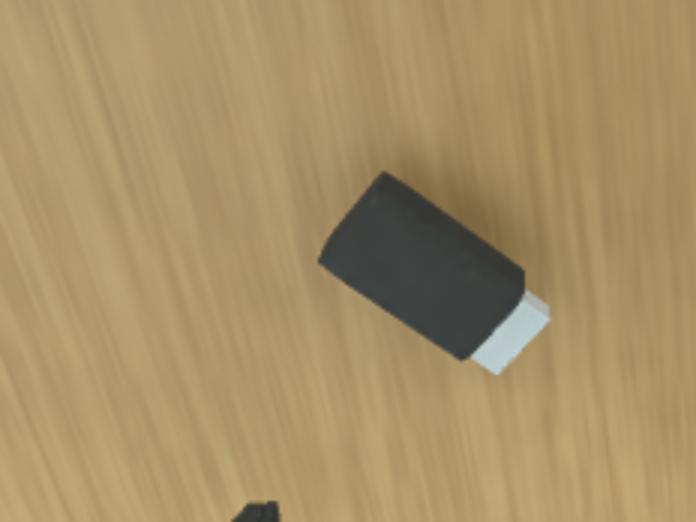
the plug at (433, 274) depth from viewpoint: 18.4 centimeters
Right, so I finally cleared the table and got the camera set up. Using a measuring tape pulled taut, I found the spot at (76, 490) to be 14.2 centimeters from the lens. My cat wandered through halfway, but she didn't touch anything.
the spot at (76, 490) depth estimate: 14.2 centimeters
